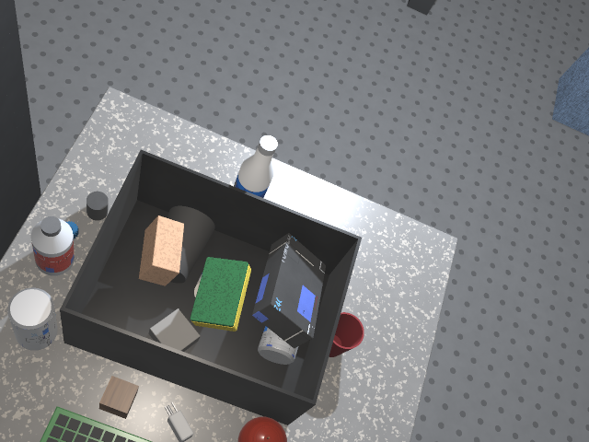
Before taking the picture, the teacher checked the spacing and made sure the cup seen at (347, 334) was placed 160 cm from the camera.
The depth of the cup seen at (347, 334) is 160 cm.
